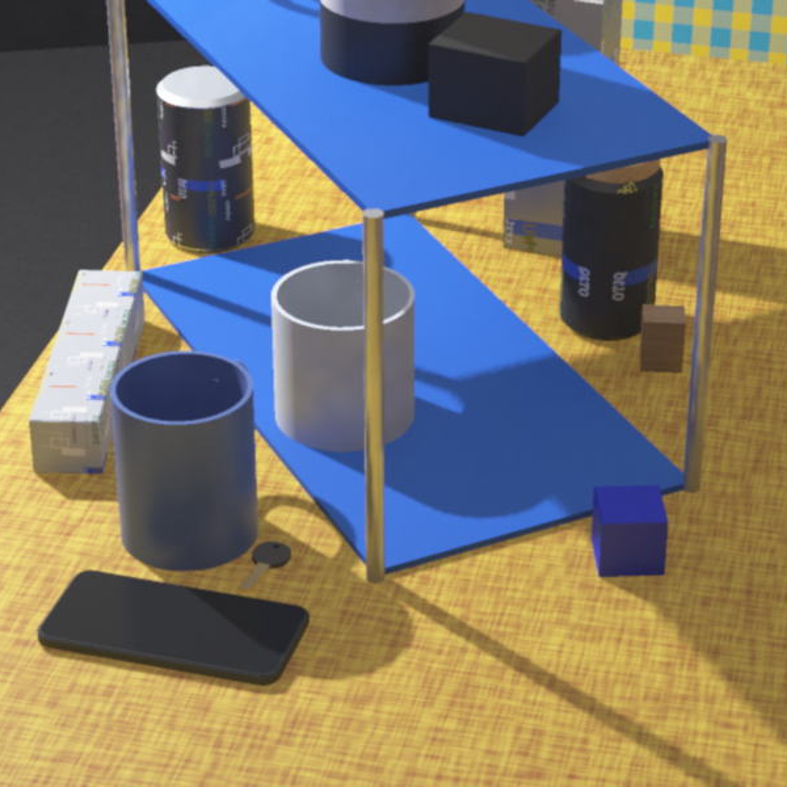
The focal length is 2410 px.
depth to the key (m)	1.4
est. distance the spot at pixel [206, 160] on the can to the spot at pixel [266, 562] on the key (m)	0.4
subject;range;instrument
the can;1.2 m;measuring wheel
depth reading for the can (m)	1.2
